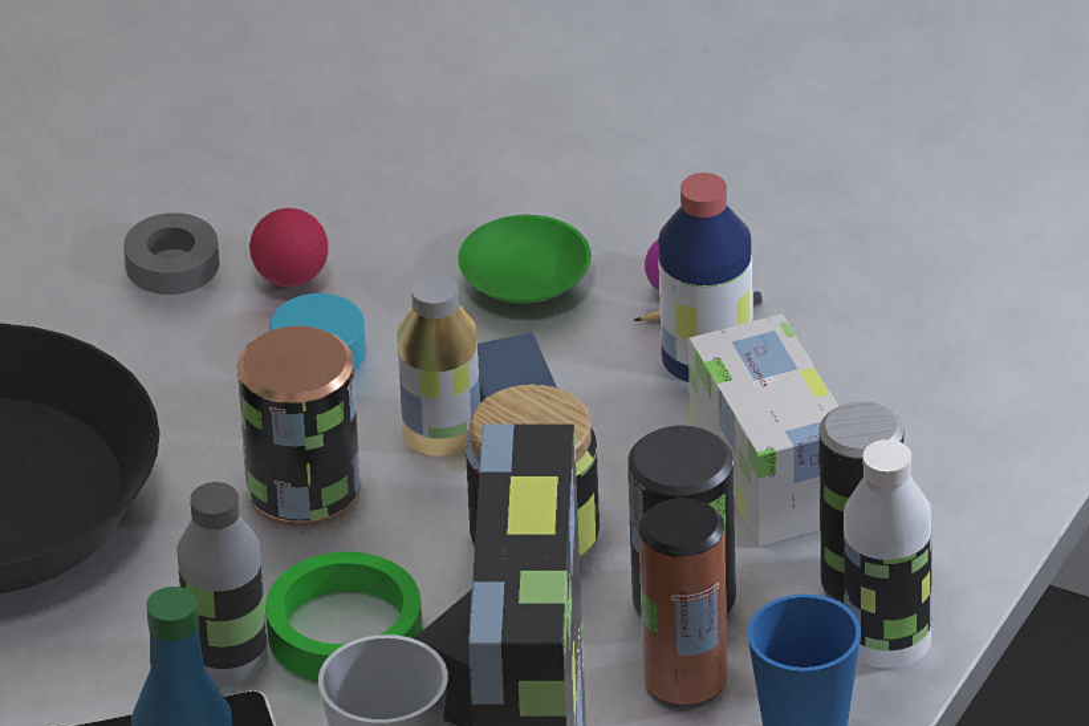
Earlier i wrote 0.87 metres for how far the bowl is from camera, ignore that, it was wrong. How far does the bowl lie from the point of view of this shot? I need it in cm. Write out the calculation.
Real size: about 8.8 cm
Endpoints: (458, 259), (590, 259)
Size in the image = 590 - 458 = 132 px
Focal length: about 8010 px
Depth = focal length * real size / size in the image = 8010 * 8.8 / 132 = 534.0 cm
